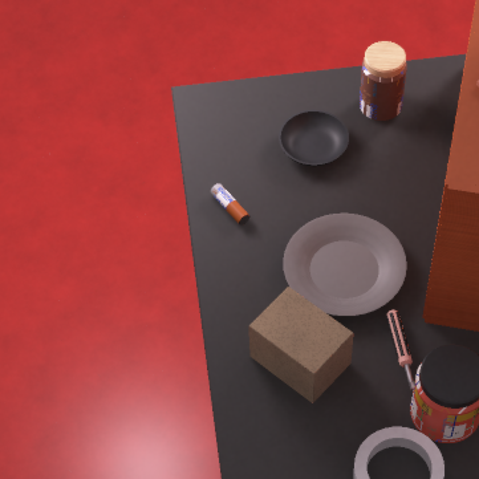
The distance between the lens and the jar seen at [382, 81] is 1.74 m.
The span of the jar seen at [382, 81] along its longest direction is 0.11 m.
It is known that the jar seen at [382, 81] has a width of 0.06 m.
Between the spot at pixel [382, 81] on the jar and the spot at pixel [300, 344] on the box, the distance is 0.42 m.
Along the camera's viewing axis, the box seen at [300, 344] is 1.58 m out.
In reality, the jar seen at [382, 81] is 0.06 m wide.
